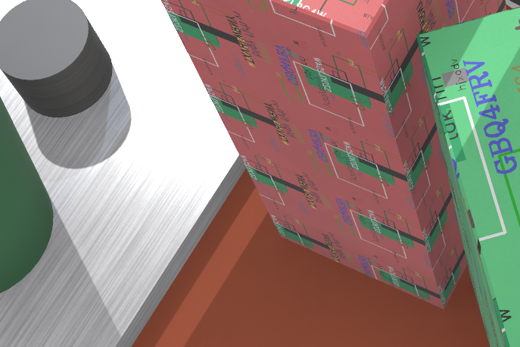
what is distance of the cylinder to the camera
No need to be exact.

55 cm.

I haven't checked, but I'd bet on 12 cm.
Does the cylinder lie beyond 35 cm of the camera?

Yes.

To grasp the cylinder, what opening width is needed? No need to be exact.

4 cm.

